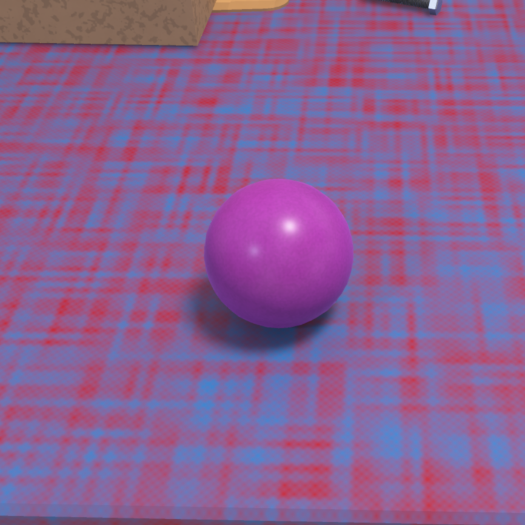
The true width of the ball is 4 cm.
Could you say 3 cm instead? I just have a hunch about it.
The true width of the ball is 4 cm.
